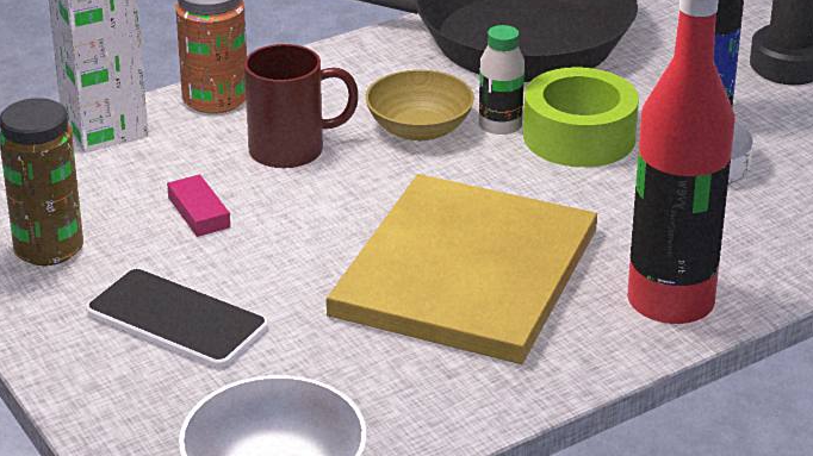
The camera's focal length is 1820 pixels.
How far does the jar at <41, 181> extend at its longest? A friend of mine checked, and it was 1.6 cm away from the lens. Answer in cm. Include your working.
1.6 cm can't be right, so I'll go by the picture.
Depth ≈ 159.6 cm
Opposite edges: (31, 99), (49, 265)
Size in the image = √((49 − 31)² + (265 − 99)²) = 167 px
Actual size = depth × size in the image ÷ focal length = 159.6 × 167 ÷ 1820 = 14.6 cm
